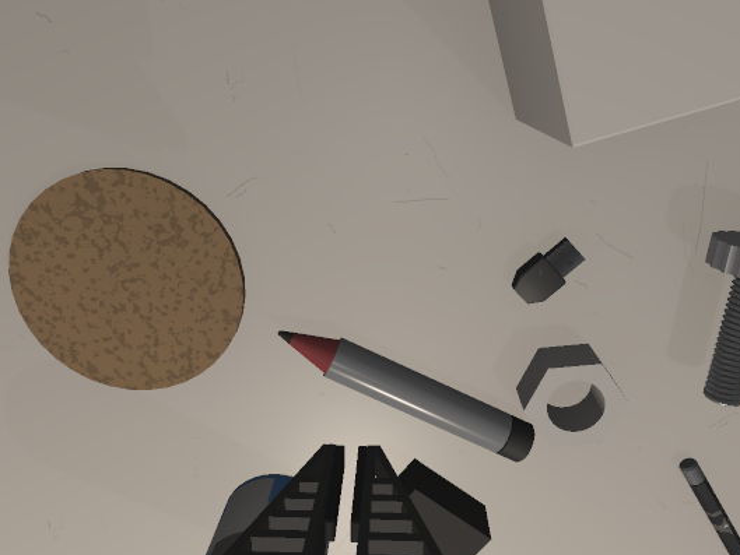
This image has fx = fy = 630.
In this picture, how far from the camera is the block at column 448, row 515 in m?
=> Approximately 0.283 m.
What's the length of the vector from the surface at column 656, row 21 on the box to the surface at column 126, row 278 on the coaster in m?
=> It's about 0.224 m.
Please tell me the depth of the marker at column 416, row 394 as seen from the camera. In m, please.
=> Maybe 0.27 m.
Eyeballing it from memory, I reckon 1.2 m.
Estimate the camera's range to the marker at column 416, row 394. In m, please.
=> It's roughly 0.27 m from the lens.
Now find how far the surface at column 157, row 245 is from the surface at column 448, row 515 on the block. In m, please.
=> Close to 0.175 m.
